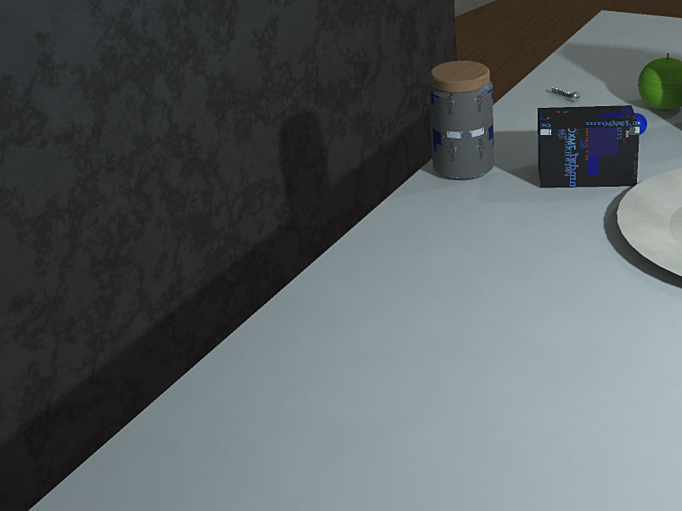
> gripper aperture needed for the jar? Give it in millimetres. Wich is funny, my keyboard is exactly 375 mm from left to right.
75 mm
